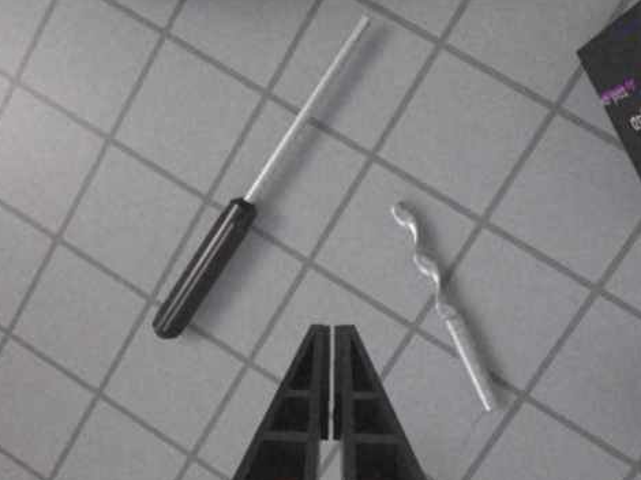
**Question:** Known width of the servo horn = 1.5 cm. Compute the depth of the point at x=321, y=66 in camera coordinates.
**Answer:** 20 cm.

